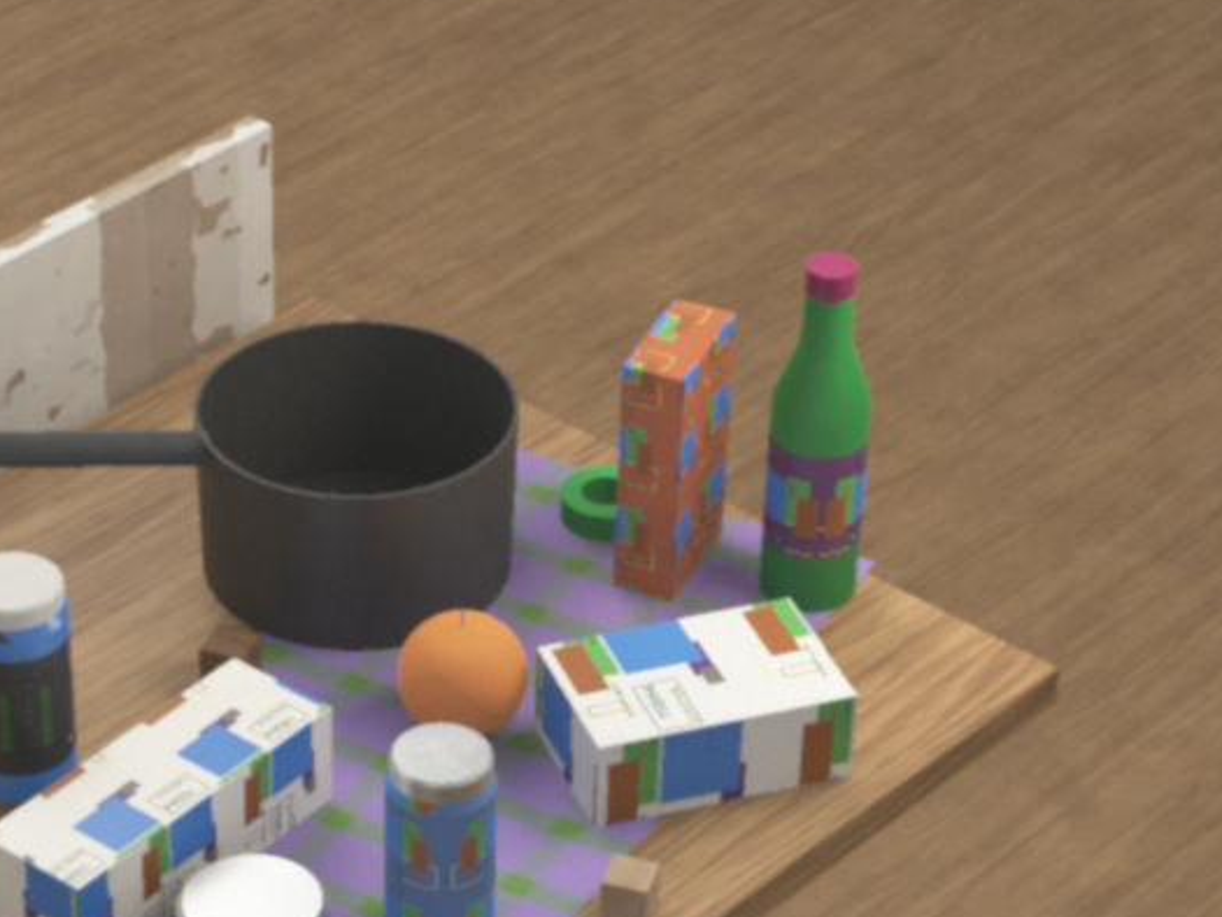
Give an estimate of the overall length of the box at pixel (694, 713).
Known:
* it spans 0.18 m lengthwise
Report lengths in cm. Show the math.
Actual size ≈ 18.0 cm (from the question)
No estimate is needed, so the answer is 18.0 cm.
